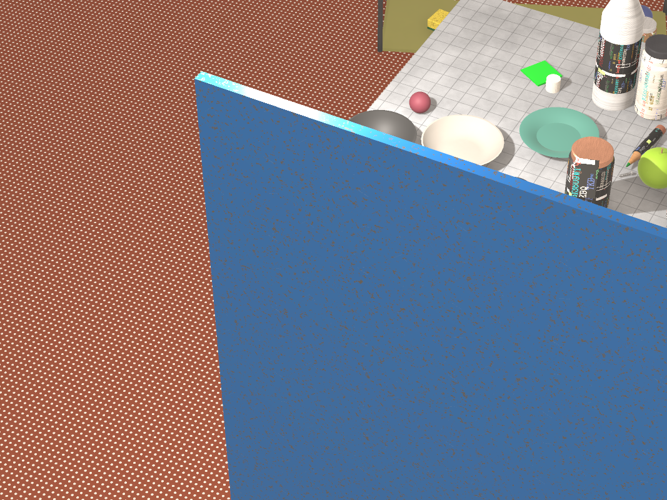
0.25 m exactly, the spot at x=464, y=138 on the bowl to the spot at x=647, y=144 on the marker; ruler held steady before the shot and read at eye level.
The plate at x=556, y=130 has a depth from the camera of 2.3 m.
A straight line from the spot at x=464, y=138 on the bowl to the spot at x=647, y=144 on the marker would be 0.25 m long.
